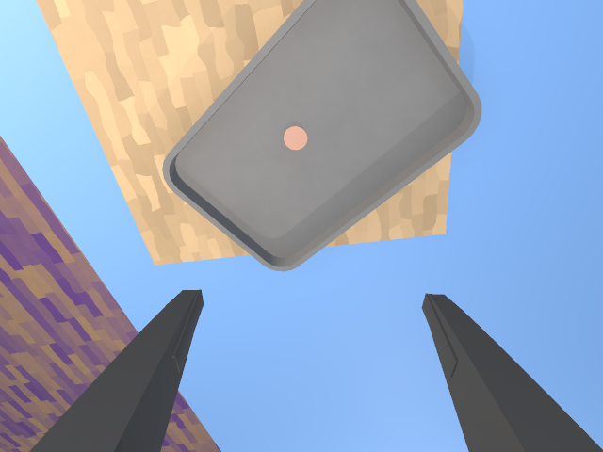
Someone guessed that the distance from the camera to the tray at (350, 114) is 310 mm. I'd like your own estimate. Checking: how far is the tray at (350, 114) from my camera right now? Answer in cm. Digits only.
28.9
